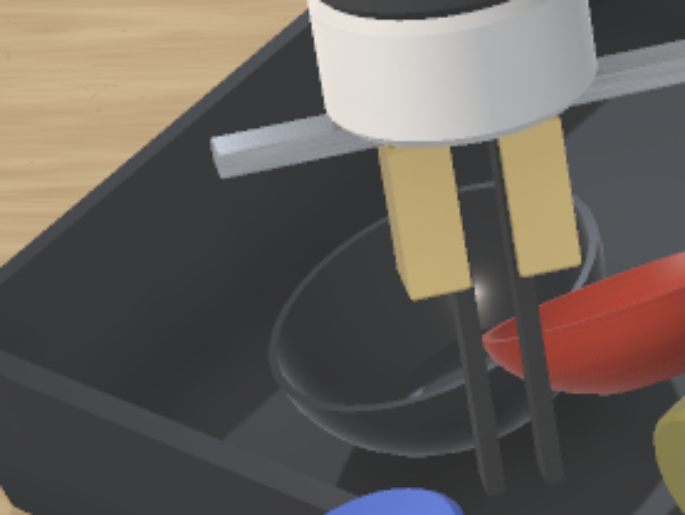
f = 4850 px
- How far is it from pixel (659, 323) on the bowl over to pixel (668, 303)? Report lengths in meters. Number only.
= 0.007
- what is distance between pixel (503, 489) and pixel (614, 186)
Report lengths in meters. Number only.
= 0.518
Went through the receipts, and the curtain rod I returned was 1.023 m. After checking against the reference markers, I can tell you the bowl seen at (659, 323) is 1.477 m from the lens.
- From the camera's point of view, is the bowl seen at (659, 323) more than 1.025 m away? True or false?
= true
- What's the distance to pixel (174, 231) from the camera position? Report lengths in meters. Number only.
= 1.732
